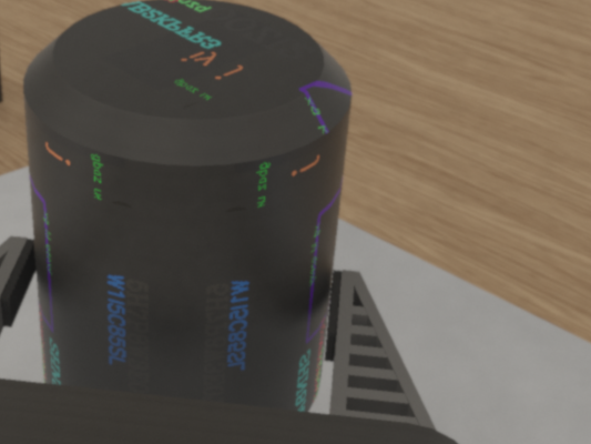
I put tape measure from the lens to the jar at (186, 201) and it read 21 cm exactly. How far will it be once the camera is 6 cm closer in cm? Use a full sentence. Going by the figure you gave, it's 15 cm.
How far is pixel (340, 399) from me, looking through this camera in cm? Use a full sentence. The depth at pixel (340, 399) is 21.5 cm.
